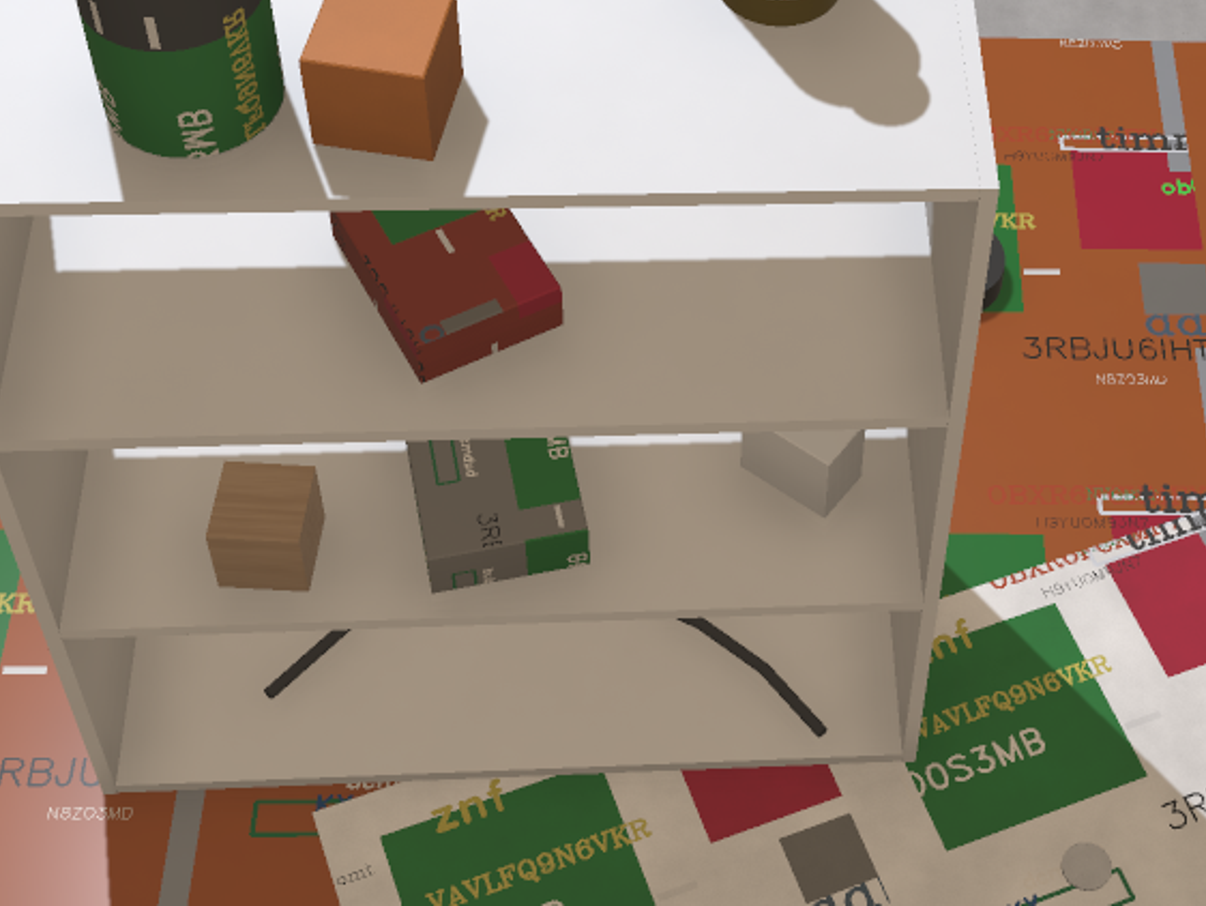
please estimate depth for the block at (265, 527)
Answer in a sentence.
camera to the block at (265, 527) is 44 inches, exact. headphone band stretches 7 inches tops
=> The block at (265, 527) has a depth from the camera of 44 inches.
